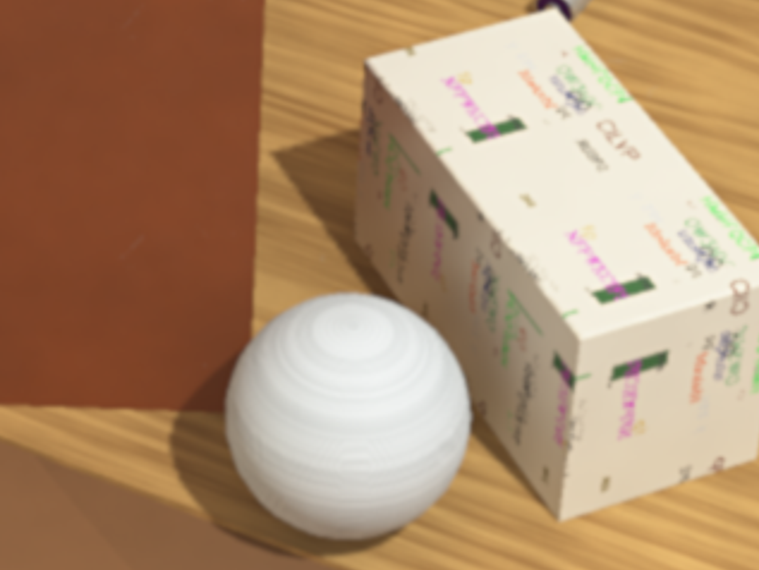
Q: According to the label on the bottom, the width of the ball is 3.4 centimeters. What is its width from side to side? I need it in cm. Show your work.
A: Real span = 3.4 cm (as stated)
No estimate is needed, so the answer is 3.4 cm.
